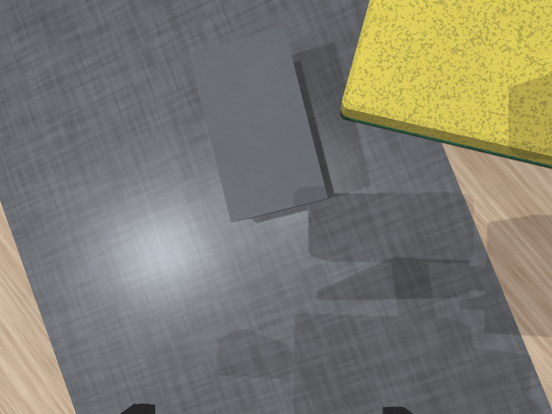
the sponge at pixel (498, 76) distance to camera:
164mm
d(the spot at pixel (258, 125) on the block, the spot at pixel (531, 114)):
116mm
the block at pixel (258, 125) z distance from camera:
161mm
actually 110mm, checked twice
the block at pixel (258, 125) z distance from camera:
110mm
